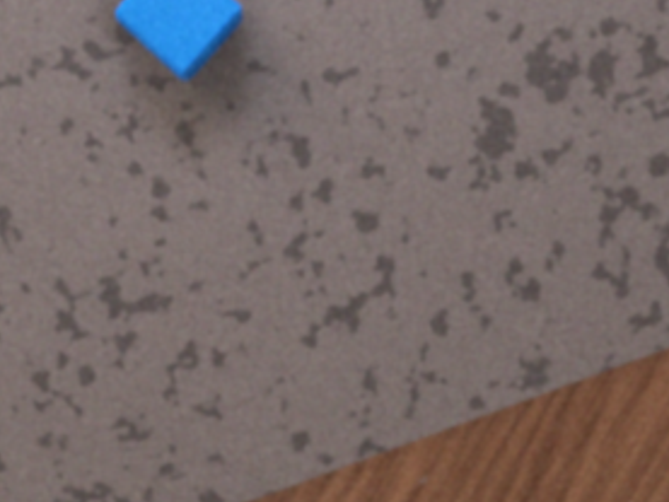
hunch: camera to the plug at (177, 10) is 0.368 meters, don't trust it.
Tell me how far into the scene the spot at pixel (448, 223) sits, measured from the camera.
Along the camera's viewing axis, the spot at pixel (448, 223) is 0.31 meters out.

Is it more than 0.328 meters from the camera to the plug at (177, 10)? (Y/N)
N

